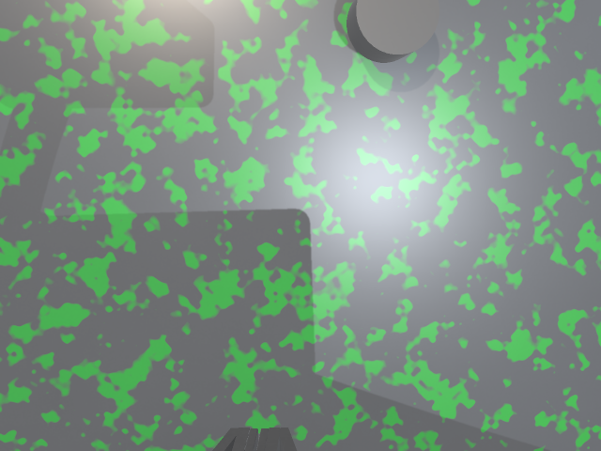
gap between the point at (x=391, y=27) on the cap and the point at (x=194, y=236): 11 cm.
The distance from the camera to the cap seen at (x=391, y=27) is 22.9 cm.
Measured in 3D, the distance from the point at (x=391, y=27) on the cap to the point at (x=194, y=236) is 11 cm.
